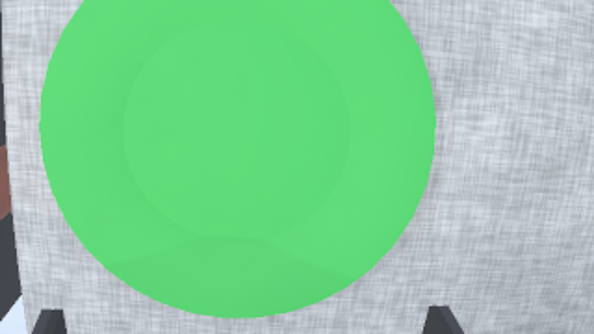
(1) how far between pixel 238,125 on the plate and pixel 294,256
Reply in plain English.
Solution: Just about 0.096 m.
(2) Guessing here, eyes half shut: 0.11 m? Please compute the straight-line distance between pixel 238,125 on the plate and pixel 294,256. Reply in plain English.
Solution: approx 0.096 m
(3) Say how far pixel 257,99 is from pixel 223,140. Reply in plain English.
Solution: The distance is about 0.034 m.
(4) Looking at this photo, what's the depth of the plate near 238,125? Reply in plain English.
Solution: About 0.339 m from the camera.
